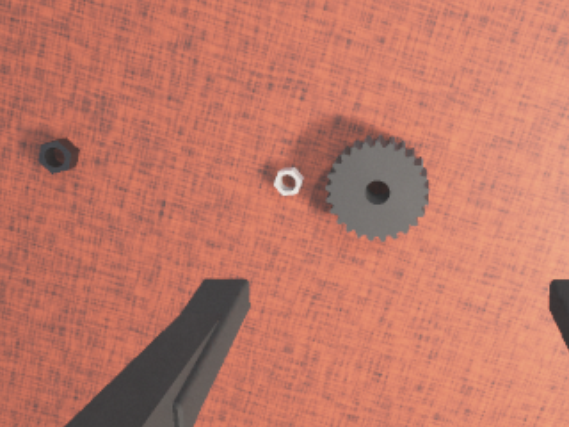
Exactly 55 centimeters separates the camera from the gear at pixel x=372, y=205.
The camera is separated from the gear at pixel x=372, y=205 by 55 centimeters.
